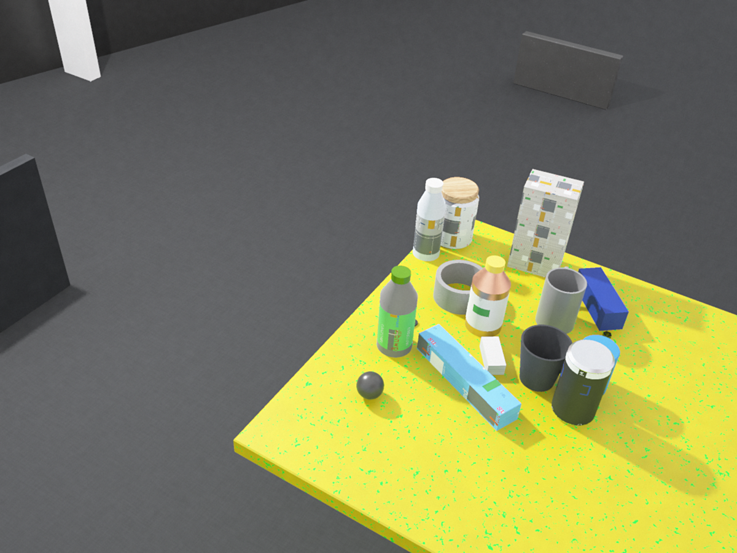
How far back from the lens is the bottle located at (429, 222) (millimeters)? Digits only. 1327
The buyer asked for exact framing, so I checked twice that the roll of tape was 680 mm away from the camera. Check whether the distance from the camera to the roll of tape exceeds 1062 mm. No.
